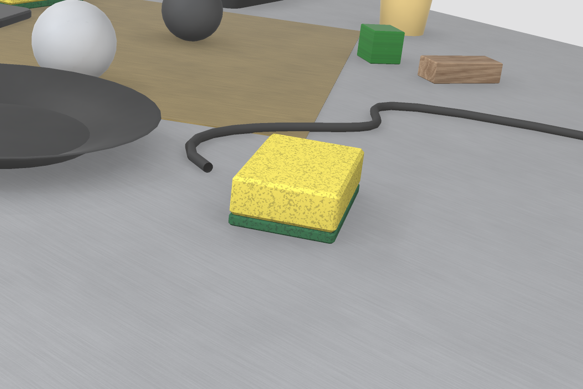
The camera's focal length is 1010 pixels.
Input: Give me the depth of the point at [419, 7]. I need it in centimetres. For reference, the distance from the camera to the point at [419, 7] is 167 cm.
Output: 167
